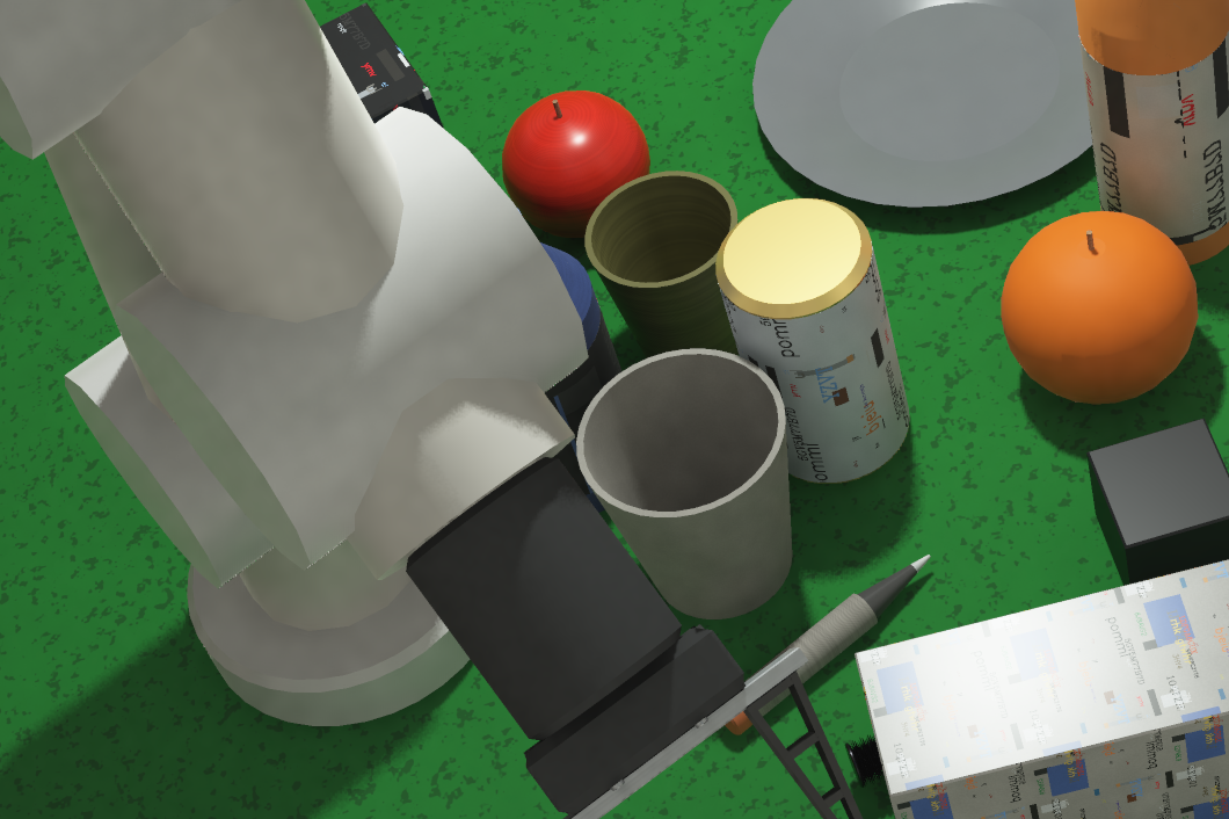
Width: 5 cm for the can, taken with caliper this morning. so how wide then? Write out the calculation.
Real span ~ 5.0 cm (given)
So the width is 5.0 cm.
